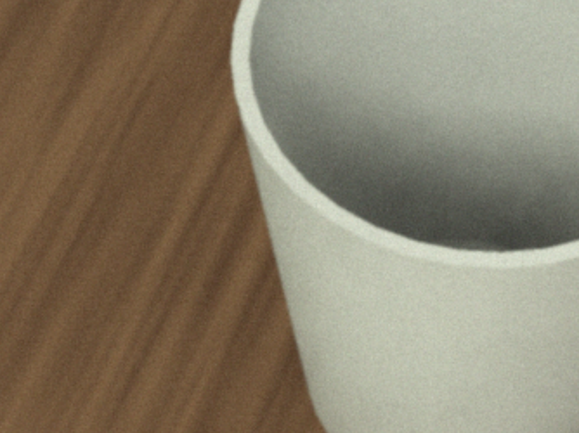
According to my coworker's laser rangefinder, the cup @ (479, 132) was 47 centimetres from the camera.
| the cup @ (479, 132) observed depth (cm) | 47 |
